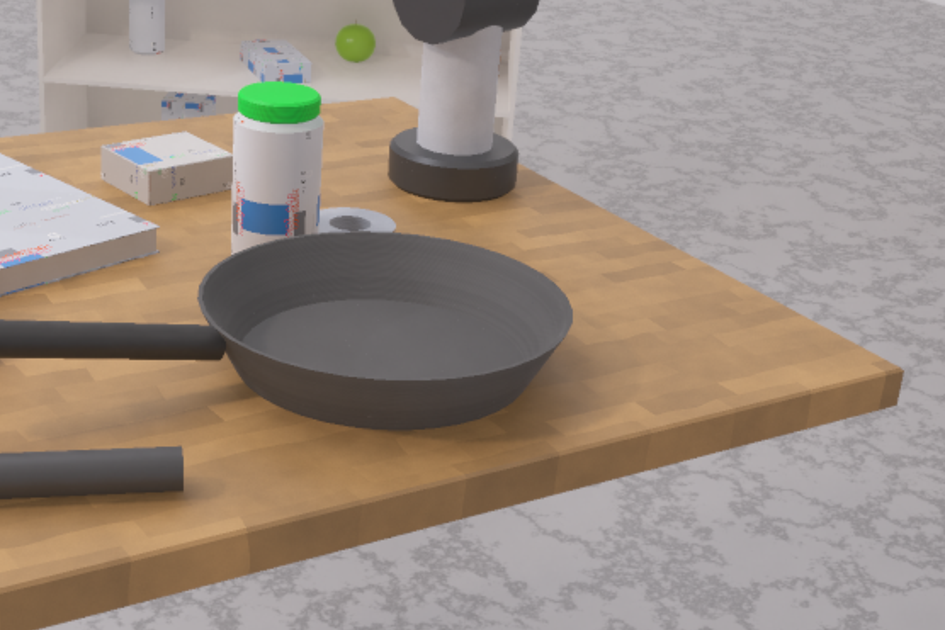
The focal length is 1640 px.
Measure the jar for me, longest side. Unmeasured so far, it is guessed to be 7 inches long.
4.4 inches
